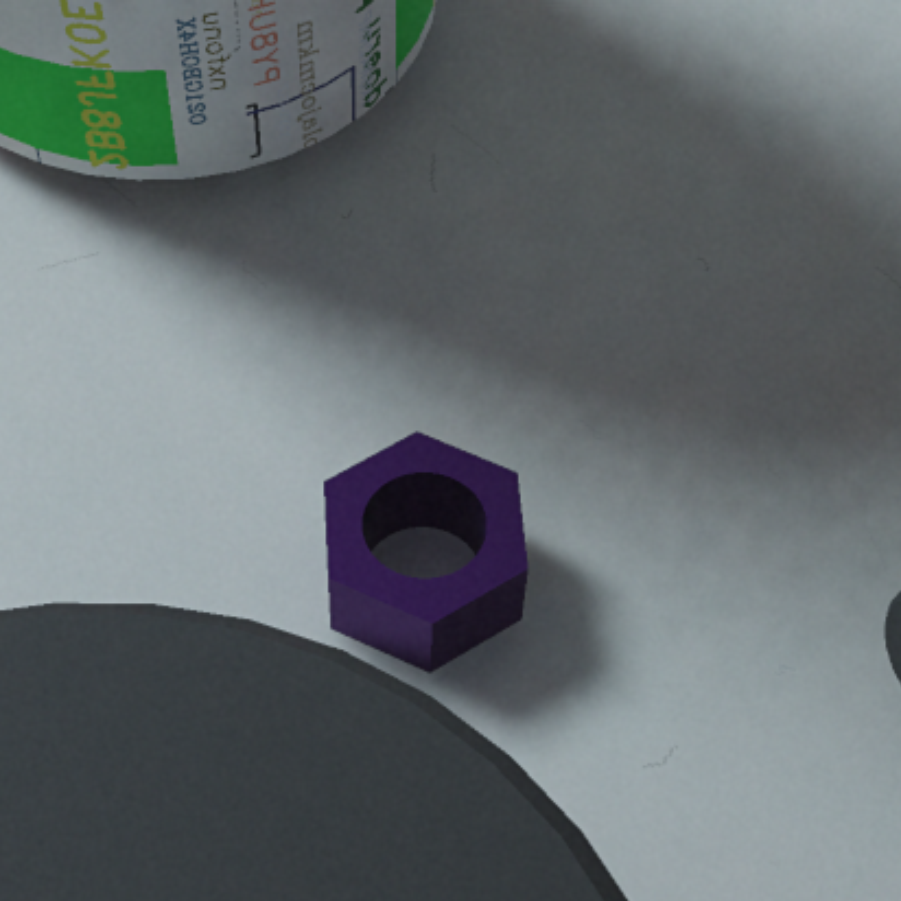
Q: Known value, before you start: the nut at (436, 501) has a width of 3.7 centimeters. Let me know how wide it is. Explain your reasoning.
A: Actual size ≈ 3.7 cm (as stated)
No estimate is needed, so the answer is 3.7 cm.
